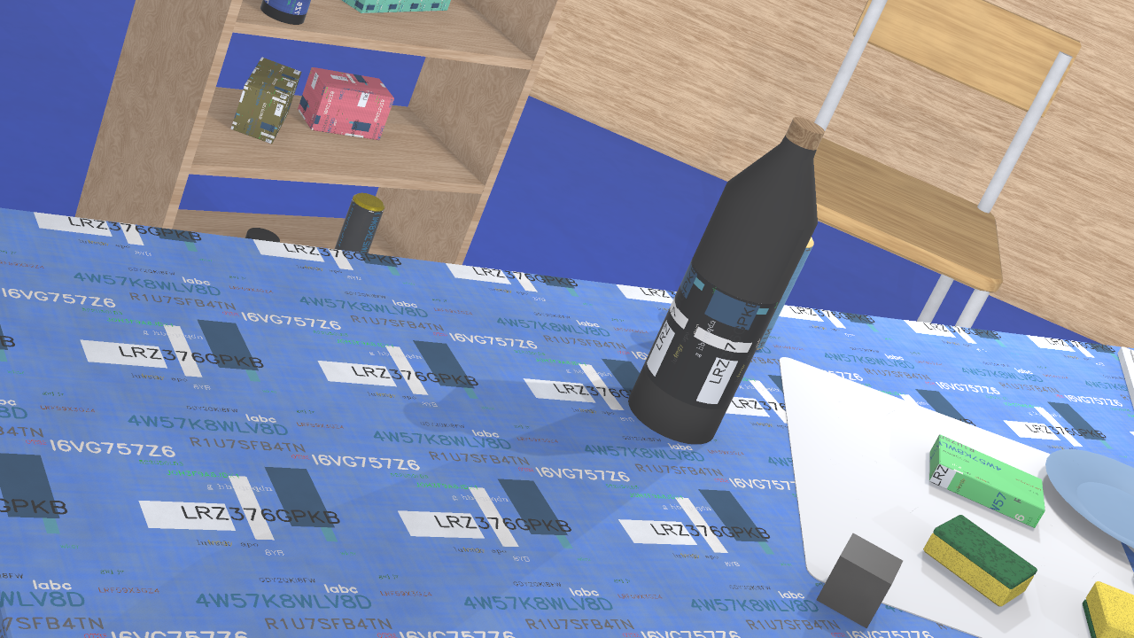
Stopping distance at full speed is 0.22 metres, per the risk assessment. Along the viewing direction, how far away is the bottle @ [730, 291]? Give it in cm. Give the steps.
Actual size ≈ 8.6 cm
Opposite edges: (692, 257), (780, 299)
Apparent size = √((780 - 692)² + (299 - 257)²) = 98 px
Focal length ≈ 1780 px
Depth = focal length × actual size / apparent size = 1780 × 8.6 / 98 = 156.2 cm
